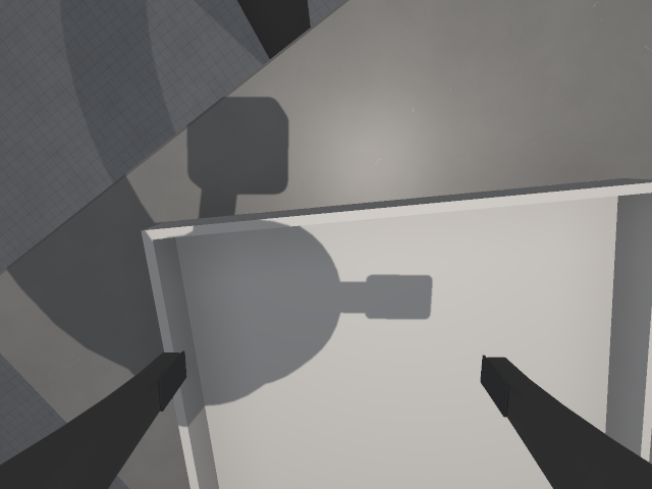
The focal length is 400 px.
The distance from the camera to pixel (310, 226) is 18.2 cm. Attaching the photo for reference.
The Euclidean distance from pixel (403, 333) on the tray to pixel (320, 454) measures 7.9 cm.
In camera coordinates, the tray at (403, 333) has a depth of 19.3 cm.
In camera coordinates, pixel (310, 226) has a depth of 18.2 cm.
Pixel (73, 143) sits 73.5 cm from the camera.
